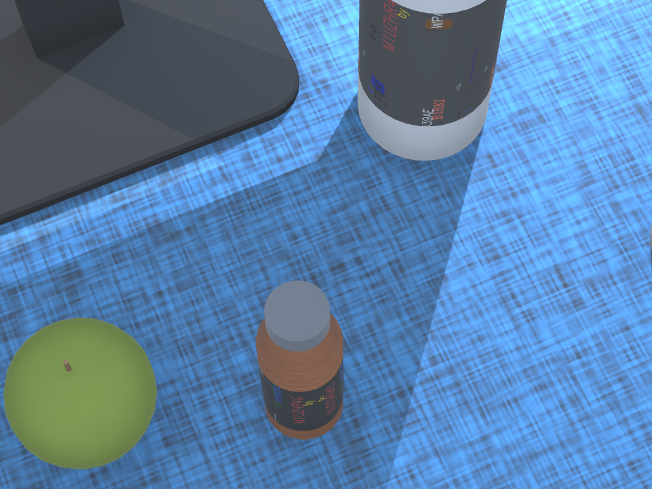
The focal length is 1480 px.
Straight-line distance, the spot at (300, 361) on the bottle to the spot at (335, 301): 13 cm.
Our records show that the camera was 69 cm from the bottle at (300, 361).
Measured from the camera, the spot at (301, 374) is 70 cm away.
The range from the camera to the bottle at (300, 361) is 69 cm.
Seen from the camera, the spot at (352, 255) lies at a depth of 83 cm.
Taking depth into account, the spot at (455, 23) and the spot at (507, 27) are 17 cm apart.
